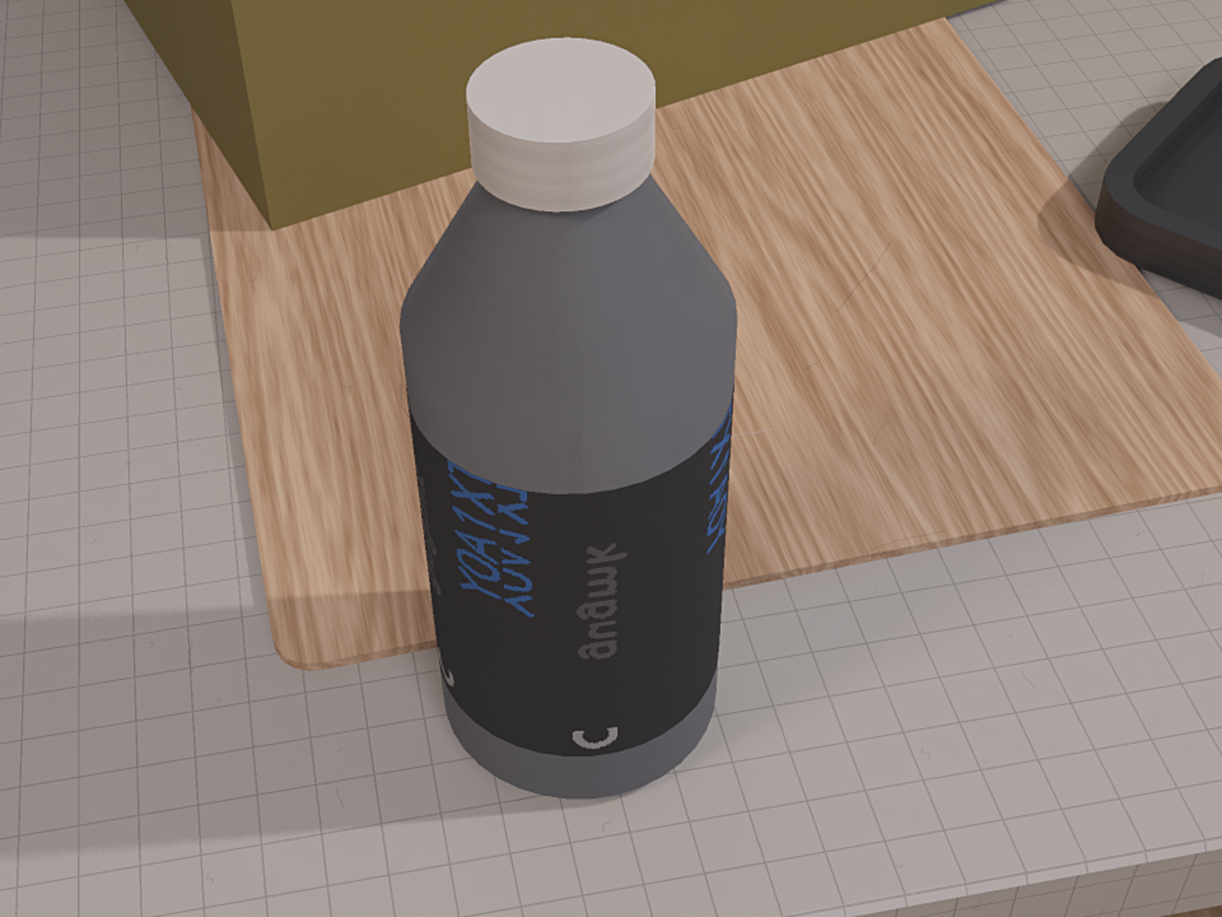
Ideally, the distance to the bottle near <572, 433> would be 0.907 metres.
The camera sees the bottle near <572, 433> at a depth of 0.29 metres.
